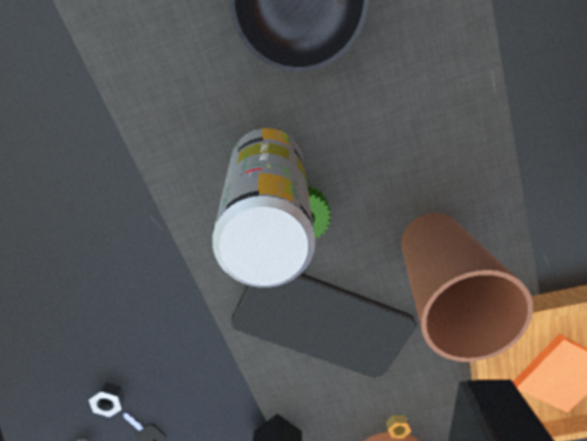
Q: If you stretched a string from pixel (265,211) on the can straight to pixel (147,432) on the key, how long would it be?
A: 13.4 in
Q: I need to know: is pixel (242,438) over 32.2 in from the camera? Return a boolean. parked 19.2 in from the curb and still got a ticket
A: False
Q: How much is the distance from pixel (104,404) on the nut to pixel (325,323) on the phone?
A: 8.7 in
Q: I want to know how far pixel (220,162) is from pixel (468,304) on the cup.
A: 8.2 in
